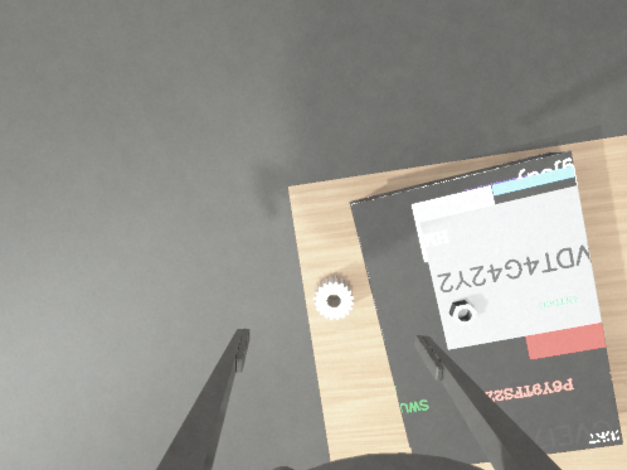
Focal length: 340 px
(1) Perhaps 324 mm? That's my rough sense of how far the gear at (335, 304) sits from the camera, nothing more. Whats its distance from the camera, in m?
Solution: approximately 0.238 m
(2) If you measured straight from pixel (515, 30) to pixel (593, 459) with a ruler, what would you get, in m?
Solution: approximately 0.292 m
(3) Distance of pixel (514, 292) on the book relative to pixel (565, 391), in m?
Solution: approximately 0.071 m
